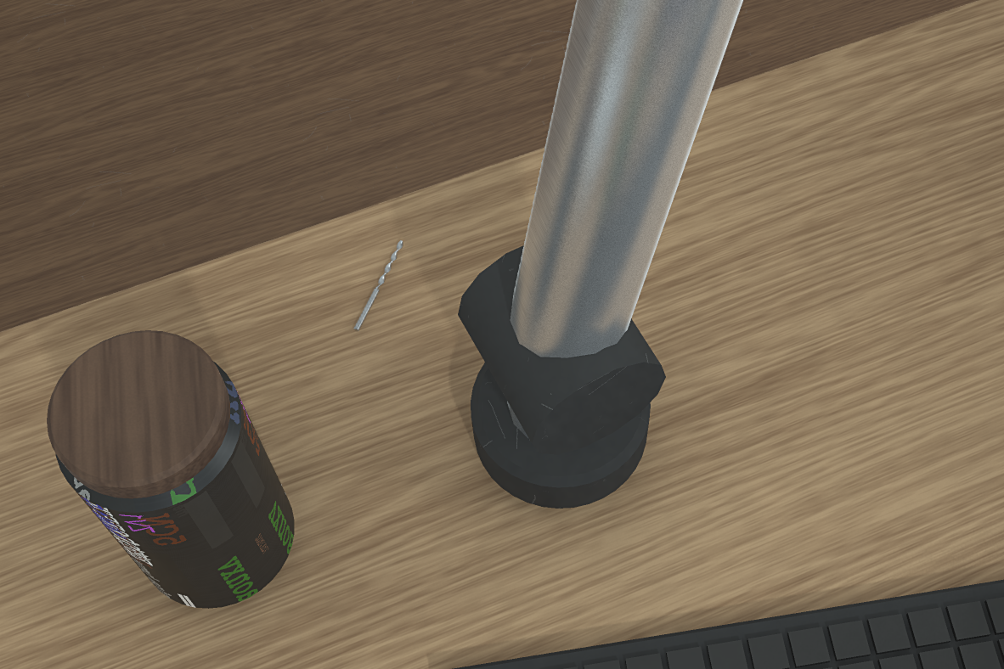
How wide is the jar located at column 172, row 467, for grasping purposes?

around 7.3 cm

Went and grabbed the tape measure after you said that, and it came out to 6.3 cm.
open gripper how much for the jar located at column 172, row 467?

6.3 cm

